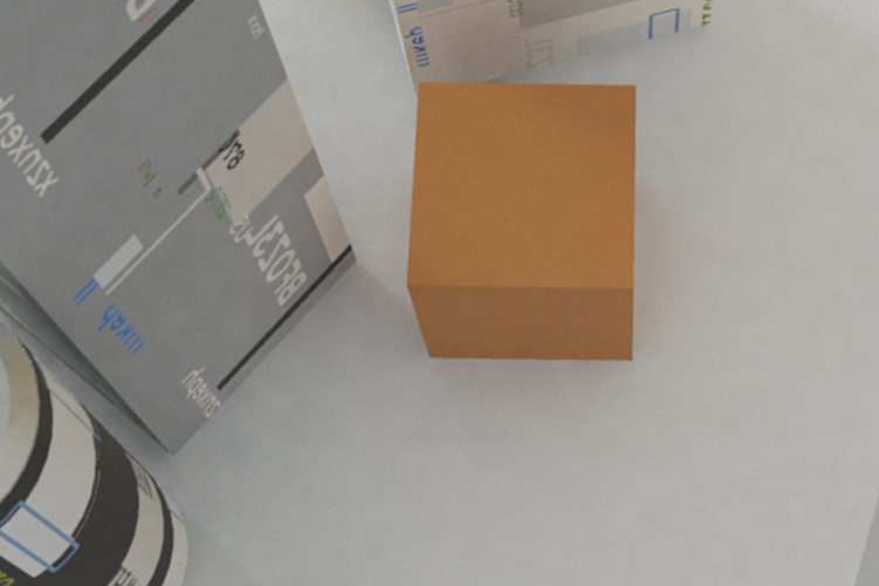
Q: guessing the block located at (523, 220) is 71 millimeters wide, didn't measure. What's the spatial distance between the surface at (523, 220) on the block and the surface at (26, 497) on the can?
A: 142 millimeters
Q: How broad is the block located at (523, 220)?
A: 55 millimeters
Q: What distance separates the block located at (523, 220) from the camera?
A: 437 millimeters
